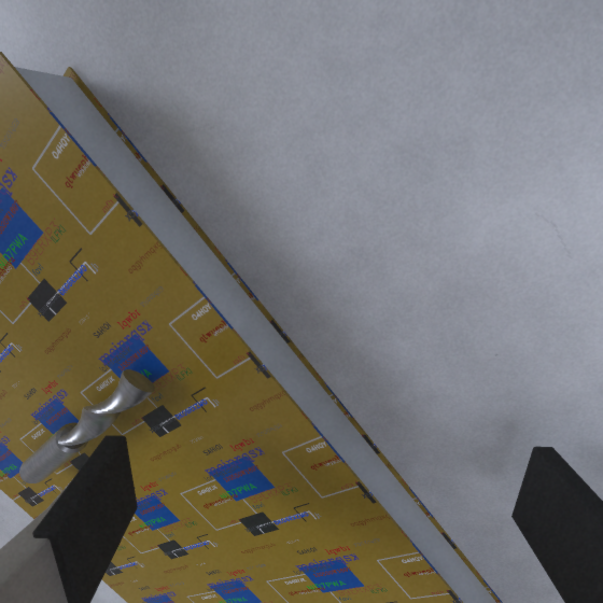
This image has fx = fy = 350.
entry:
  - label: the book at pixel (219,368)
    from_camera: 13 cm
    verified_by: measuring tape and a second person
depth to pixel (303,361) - 15 cm
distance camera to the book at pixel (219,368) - 13 cm
